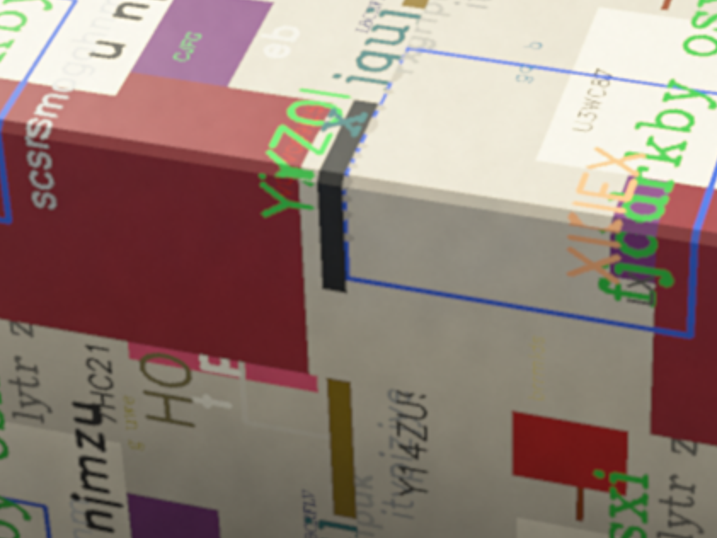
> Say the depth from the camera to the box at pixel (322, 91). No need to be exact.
About 11 in.
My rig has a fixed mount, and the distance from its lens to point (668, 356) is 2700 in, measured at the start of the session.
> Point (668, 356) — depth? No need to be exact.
2700 in can't be right. It looks like about 11 in.
